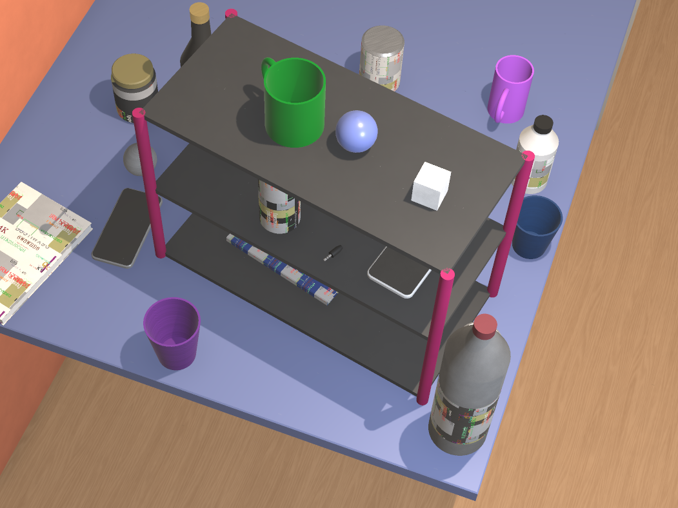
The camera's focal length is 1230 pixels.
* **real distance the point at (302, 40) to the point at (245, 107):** 0.59 m
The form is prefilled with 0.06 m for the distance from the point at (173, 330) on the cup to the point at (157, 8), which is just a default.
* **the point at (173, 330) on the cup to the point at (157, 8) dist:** 0.71 m
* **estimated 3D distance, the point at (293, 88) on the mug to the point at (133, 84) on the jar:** 0.47 m
